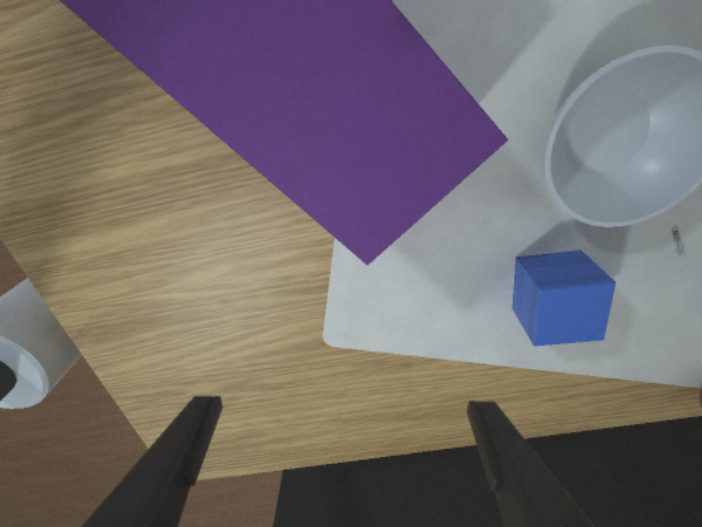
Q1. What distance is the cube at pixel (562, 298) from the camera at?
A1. It's 263 millimetres away.

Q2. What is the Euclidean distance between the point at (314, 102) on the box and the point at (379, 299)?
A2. roughly 179 millimetres

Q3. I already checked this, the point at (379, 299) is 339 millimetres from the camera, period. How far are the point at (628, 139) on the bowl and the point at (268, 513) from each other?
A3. Straight line: 2480 millimetres.

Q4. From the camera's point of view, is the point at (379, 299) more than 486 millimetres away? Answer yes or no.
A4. no

